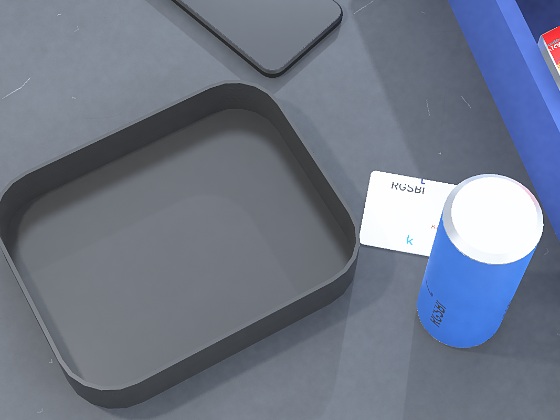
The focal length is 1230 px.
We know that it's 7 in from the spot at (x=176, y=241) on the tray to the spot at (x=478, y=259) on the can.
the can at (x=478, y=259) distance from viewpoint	20 in
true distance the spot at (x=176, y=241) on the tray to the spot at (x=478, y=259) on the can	7 in
